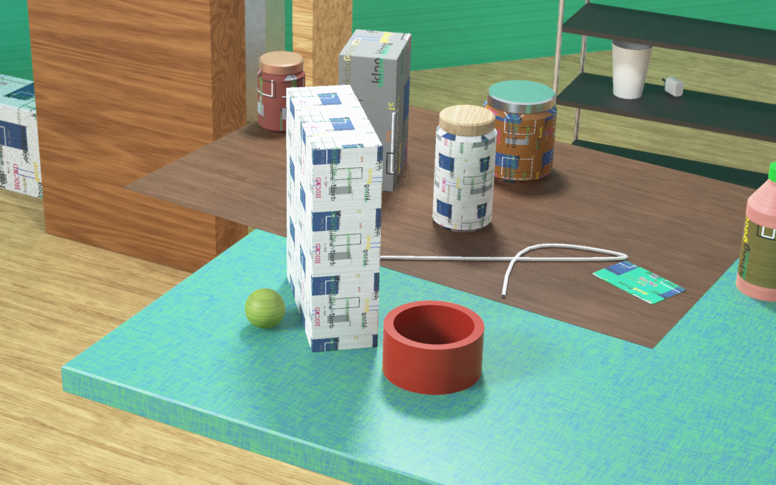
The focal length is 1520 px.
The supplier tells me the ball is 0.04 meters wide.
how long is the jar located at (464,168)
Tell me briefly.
The true length of the jar located at (464,168), not its pixel size, is 0.15 meters.
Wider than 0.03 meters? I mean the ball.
Yep
